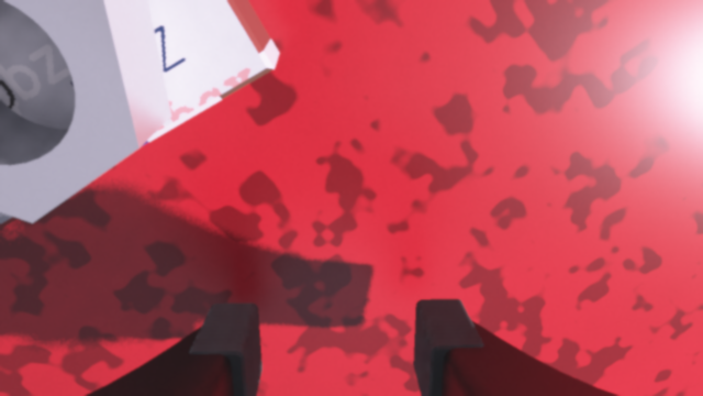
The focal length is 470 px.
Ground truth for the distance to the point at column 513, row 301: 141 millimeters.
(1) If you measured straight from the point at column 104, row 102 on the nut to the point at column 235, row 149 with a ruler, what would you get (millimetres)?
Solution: 49 millimeters
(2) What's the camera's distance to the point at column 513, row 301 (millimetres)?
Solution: 141 millimeters
